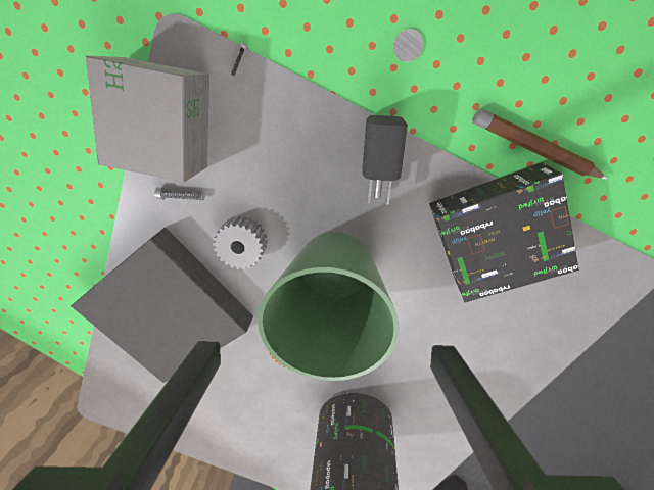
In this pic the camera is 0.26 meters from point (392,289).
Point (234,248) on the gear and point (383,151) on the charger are 0.119 meters apart.
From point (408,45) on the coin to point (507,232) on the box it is 0.117 meters.
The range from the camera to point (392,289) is 0.26 meters.
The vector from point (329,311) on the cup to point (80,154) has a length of 0.196 meters.
